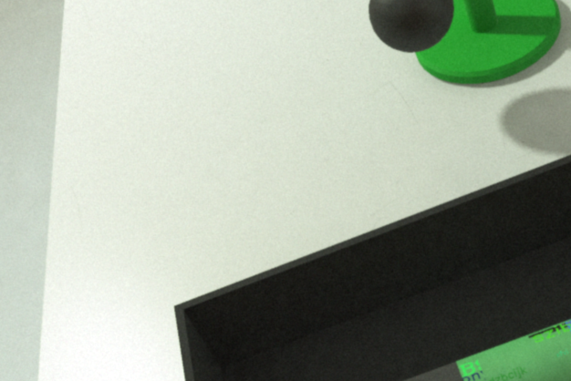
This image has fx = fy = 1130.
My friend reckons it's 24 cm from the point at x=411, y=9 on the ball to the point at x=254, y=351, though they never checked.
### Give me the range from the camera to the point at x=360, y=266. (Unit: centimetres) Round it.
78

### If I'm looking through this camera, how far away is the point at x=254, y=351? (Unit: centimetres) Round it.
82

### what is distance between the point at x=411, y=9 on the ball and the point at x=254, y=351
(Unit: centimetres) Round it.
28

